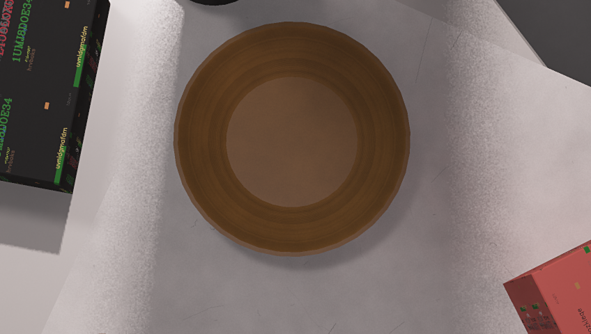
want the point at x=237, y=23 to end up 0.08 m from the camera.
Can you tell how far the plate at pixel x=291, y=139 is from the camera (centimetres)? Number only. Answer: 131
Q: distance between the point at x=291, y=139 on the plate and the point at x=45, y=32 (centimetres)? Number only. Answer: 18
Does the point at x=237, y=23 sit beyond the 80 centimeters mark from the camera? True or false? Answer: True.
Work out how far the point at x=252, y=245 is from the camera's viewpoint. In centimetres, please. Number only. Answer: 128
